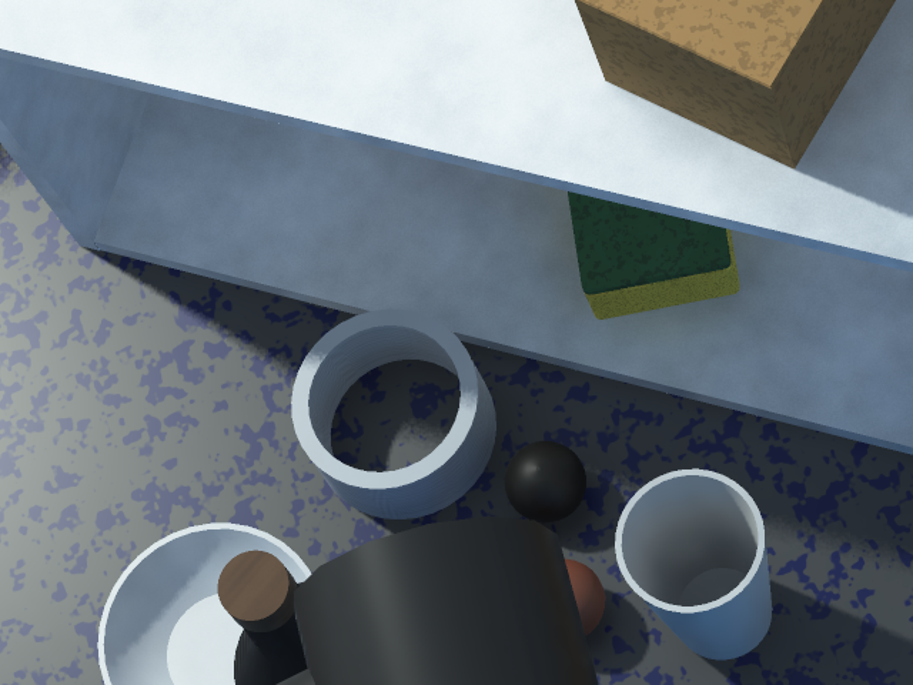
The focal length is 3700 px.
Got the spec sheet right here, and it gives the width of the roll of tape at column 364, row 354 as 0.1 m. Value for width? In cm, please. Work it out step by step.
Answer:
True span ~ 10.0 cm (from the question)
Answer: 10.0 cm
